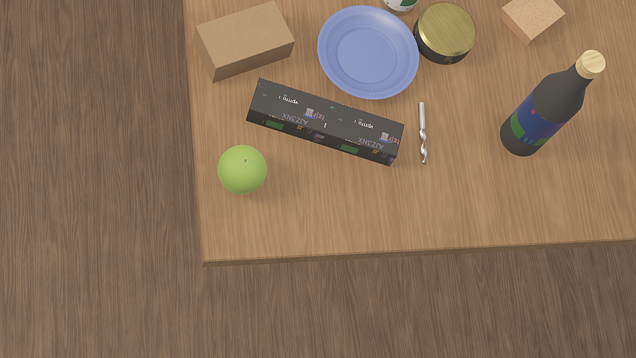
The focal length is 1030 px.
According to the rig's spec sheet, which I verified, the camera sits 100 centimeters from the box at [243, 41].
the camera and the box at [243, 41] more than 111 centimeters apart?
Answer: No.
